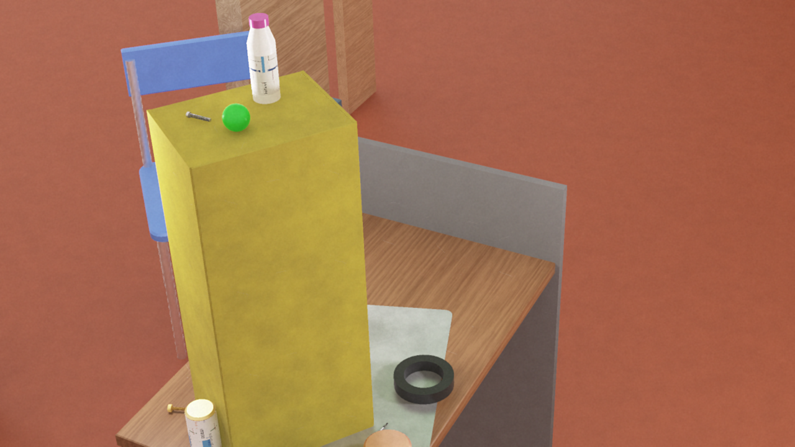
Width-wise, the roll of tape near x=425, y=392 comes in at 11 centimetres.
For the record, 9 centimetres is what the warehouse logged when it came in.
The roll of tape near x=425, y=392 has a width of 9 centimetres.
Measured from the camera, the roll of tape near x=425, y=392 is 177 centimetres away.
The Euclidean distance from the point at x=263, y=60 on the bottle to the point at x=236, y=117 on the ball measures 9 centimetres.
